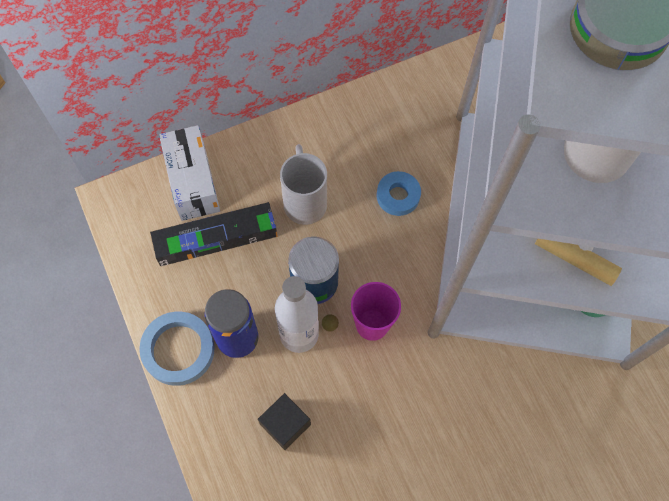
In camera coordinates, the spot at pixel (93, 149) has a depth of 165.9 centimeters.
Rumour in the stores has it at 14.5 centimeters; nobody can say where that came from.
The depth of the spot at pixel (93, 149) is 165.9 centimeters.
